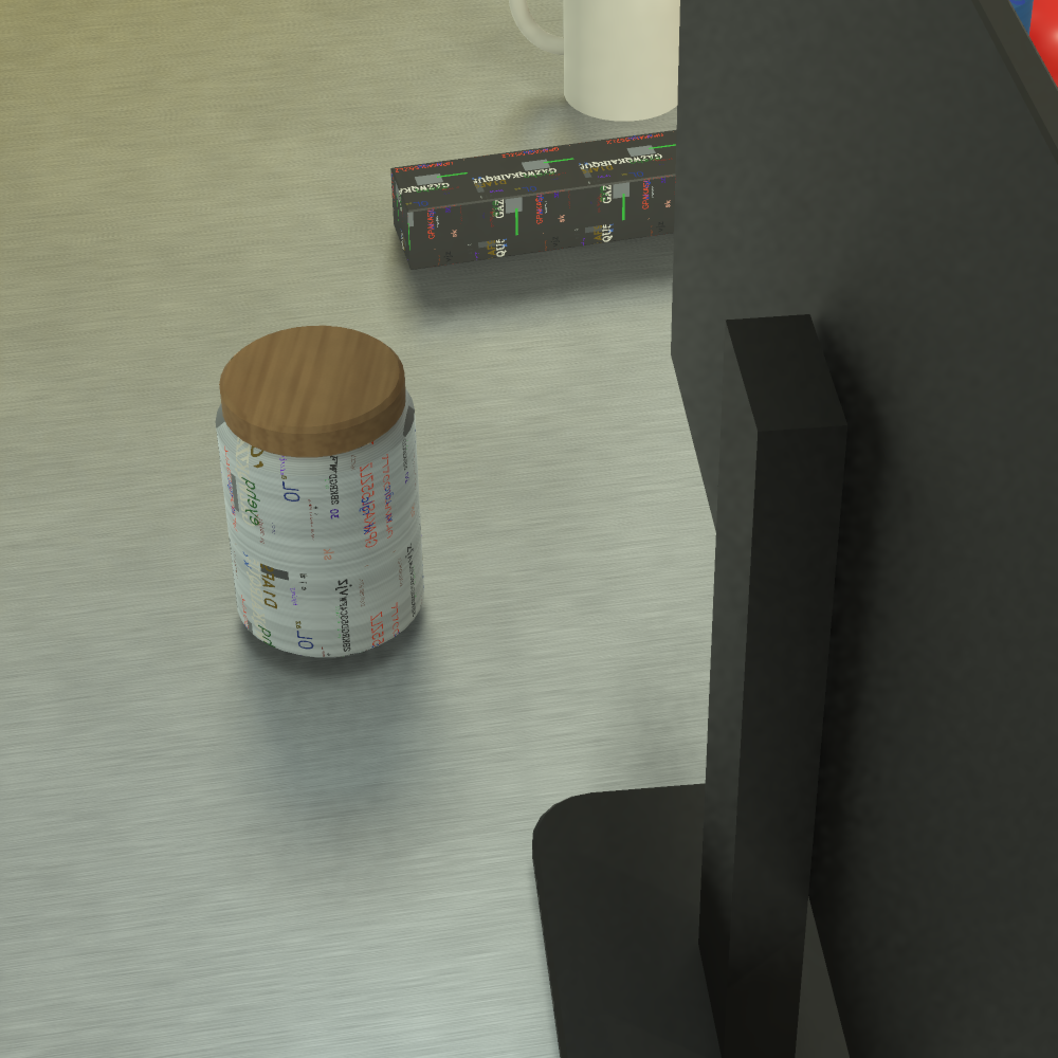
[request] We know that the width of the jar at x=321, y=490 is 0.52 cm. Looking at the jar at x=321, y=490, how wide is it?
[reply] I think there's been a mix-up: it looks like 7.8 cm, not 0.52 cm.
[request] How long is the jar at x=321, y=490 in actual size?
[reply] about 13.6 cm
